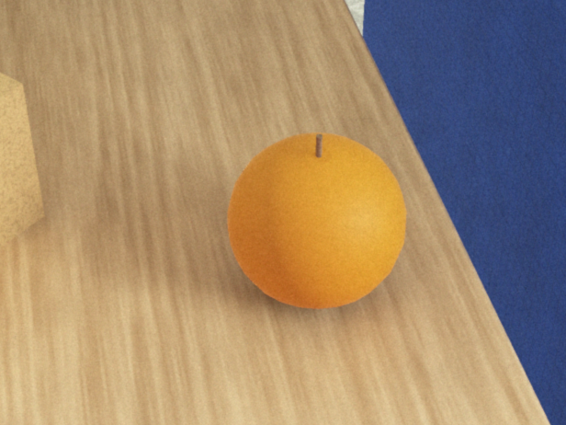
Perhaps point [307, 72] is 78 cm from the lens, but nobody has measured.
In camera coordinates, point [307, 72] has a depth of 65.4 cm.
